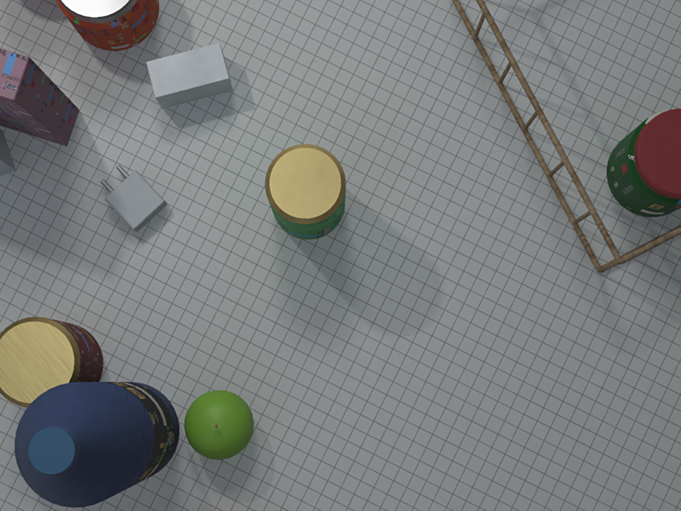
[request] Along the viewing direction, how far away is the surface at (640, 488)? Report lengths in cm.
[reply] 111.8 cm.
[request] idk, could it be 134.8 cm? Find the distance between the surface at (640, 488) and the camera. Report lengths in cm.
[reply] 111.8 cm.
